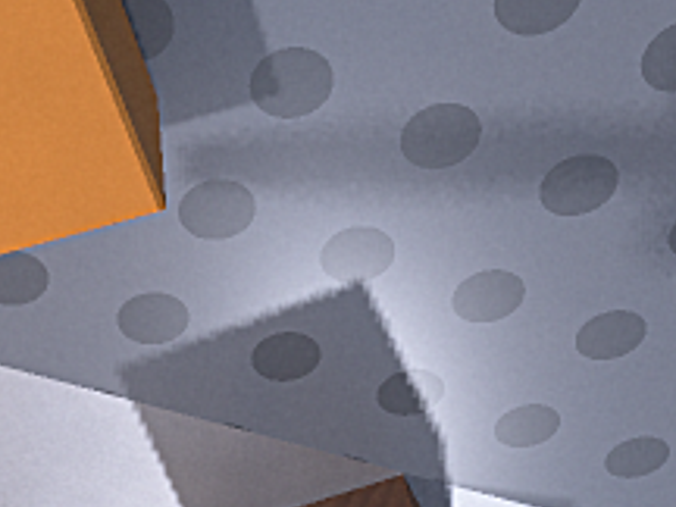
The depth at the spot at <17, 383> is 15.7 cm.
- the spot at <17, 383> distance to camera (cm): 15.7
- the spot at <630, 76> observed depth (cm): 13.9
